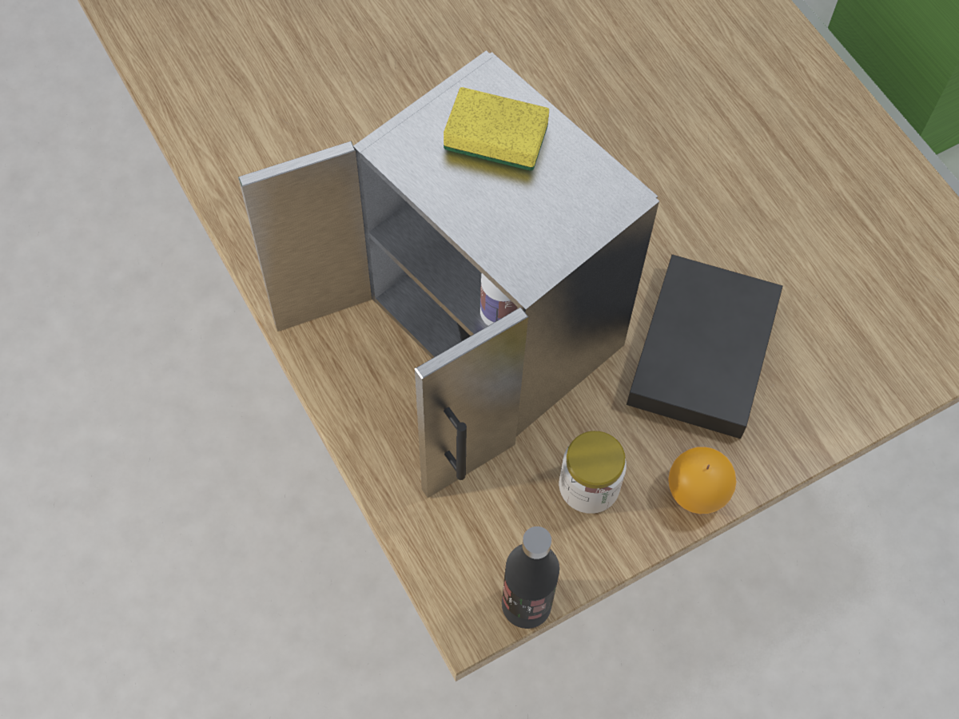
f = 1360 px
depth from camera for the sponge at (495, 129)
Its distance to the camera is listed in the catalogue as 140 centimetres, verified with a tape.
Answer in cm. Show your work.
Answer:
Distance from the camera = 140.0 cm (your figure)
So the depth is 140.0 cm.
